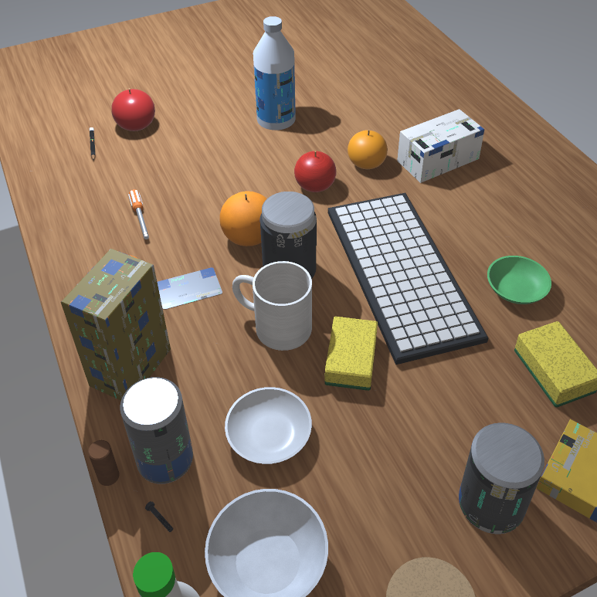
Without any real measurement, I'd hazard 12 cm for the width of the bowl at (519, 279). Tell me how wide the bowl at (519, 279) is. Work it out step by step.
Depth ≈ 109.6 cm
Opposite edges: (488, 279), (551, 279)
Size in pixels = 551 - 488 = 63 px
Focal length ≈ 770 px
True size = depth × size in pixels / focal length = 109.6 × 63 / 770 = 9.0 cm
